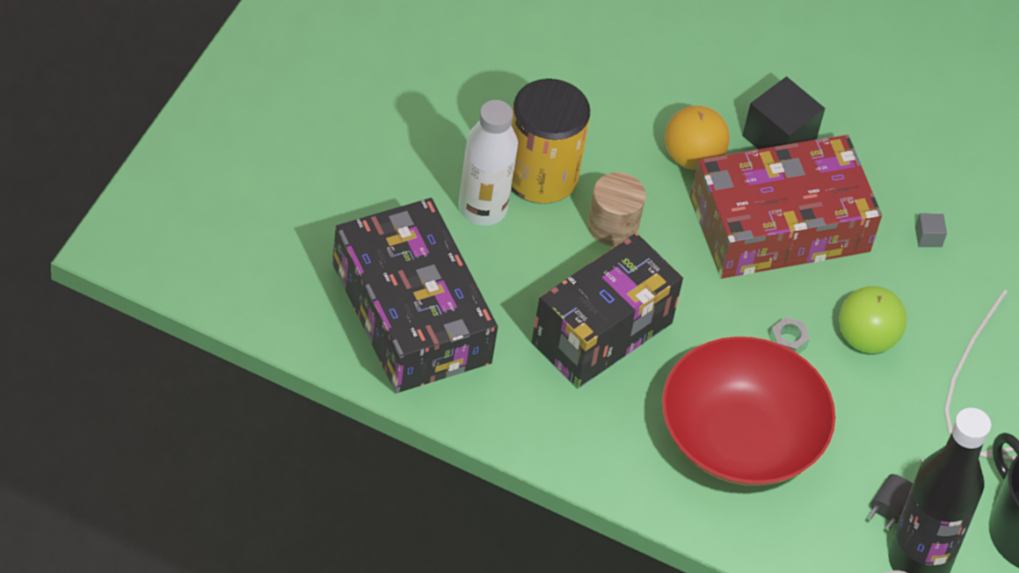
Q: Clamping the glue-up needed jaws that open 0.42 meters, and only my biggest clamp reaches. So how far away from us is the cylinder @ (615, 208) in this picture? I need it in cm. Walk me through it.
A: Physical span ~ 5.0 cm
Edge pixels: (590, 204), (641, 214)
Span in pixels = sqrt((641 - 590)**2 + (214 - 204)**2) = 52 px
Focal length ~ 3260 px
Depth = focal length * physical span / span in pixels = 3260 * 5.0 / 52 = 313.5 cm
